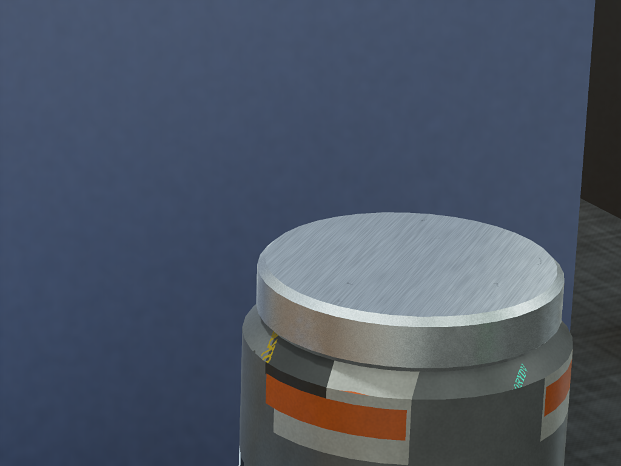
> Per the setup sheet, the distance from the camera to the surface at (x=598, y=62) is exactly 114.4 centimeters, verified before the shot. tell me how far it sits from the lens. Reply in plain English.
The camera is 114.4 centimeters from the surface at (x=598, y=62).
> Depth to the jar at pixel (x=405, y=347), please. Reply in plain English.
The camera is 44.8 centimeters from the jar at pixel (x=405, y=347).
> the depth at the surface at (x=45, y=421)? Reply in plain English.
It's 58.5 centimeters away.
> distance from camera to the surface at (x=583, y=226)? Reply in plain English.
The camera is 83.3 centimeters from the surface at (x=583, y=226).
